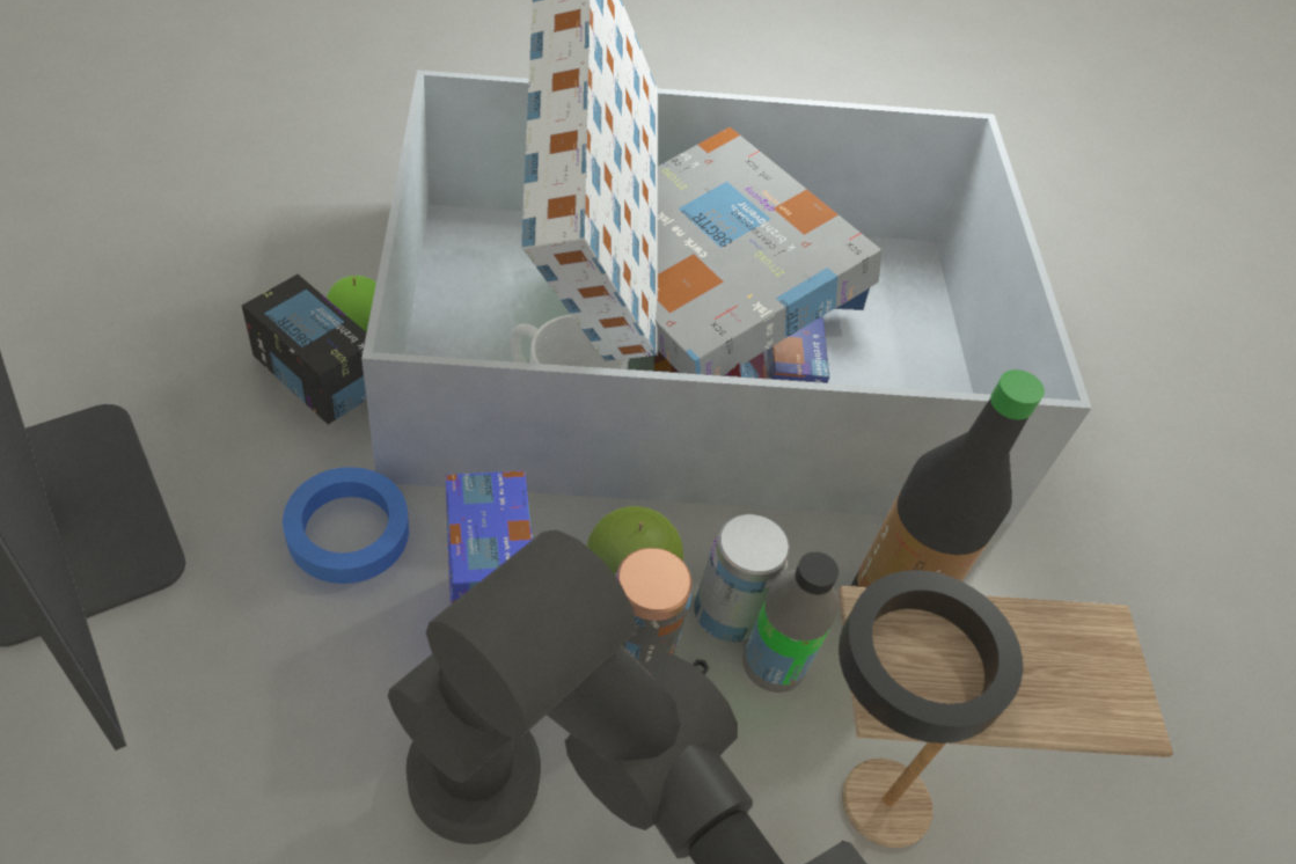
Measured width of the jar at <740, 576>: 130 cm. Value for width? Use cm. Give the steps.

130 cm can't be right, so I'll go by the picture.
Depth: about 88.1 cm
Endpoints: (707, 559), (767, 592)
Size in pixels = sqrt((767 - 707)^2 + (592 - 559)^2) = 68 px
Focal length: about 1110 px
Real size = depth * size in pixels / focal length = 88.1 * 68 / 1110 = 5.4 cm
